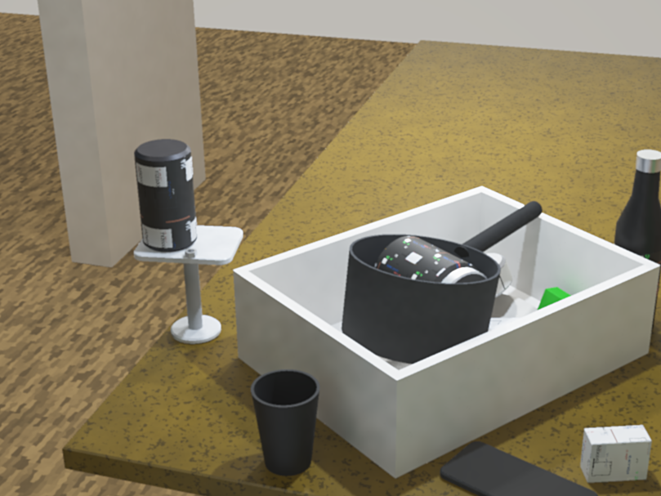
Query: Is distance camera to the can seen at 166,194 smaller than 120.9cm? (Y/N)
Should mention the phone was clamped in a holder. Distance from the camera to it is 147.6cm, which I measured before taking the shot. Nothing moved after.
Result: N.
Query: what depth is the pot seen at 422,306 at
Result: Around 133.1cm.
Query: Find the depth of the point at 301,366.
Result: Around 141.2cm.
